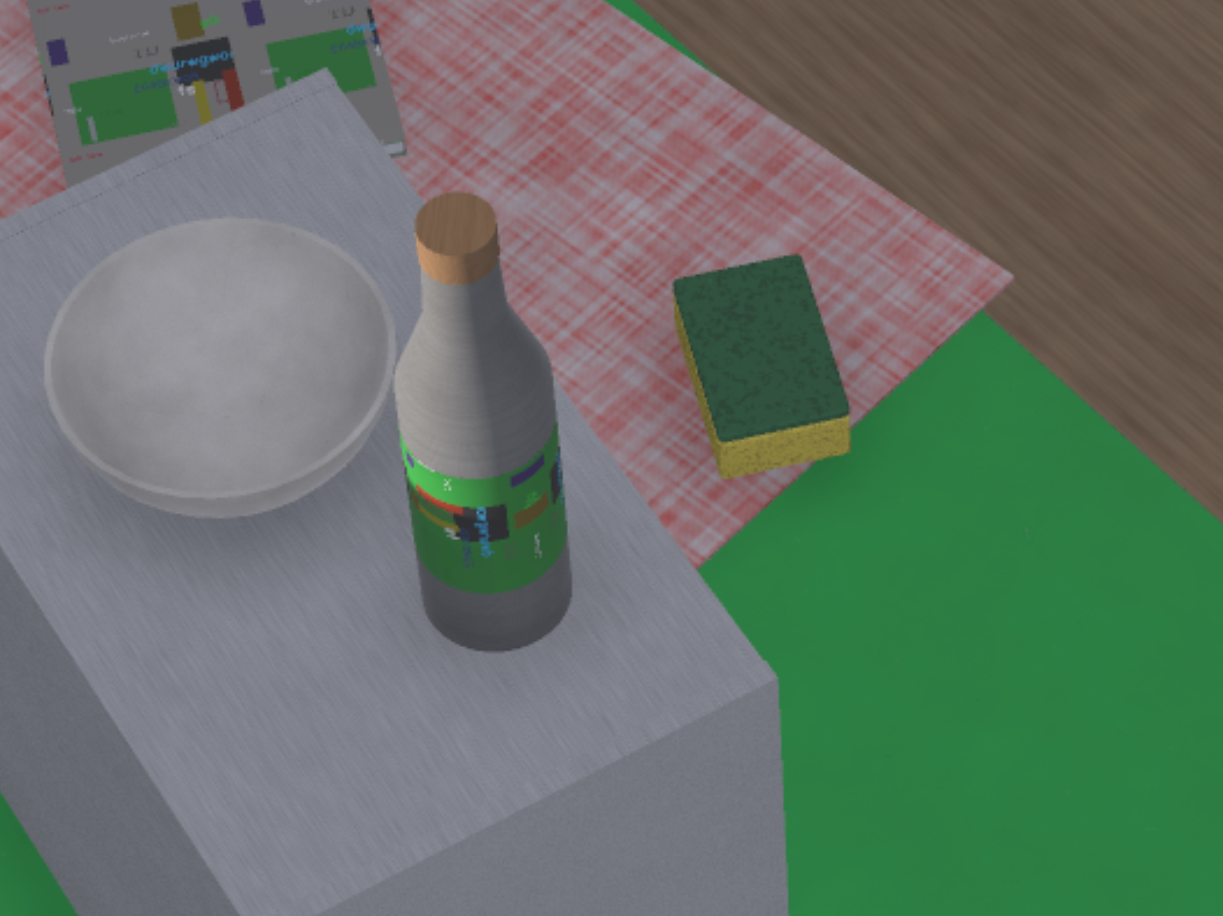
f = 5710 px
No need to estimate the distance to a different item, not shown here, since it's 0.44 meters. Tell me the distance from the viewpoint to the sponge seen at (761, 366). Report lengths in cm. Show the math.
Actual size ≈ 6.6 cm
Endpoints: (693, 386), (829, 346)
Size in pixels = √((829 - 693)² + (386 - 346)²) = 142 px
Depth = focal length × actual size / size in pixels = 5710 × 6.6 / 142 = 265.4 cm
